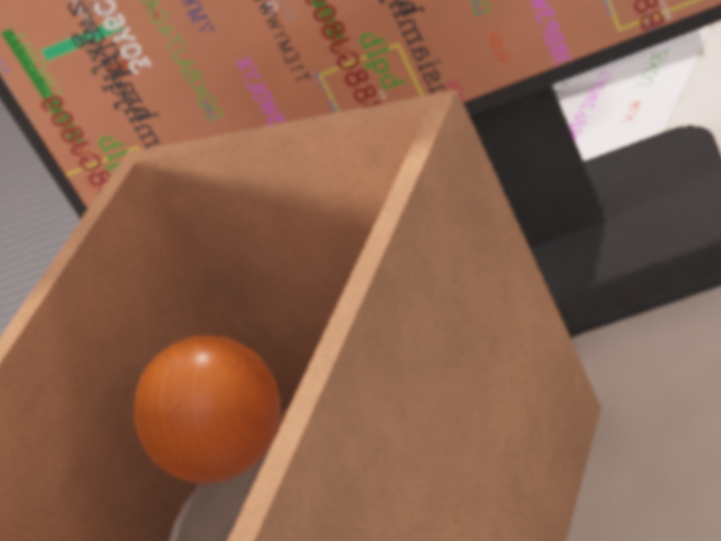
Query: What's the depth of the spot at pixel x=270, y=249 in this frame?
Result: 0.81 m.
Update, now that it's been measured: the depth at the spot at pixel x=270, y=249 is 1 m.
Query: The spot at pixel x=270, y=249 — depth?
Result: 1 m.
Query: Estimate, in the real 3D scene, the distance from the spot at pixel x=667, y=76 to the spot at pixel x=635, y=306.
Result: 0.318 m.
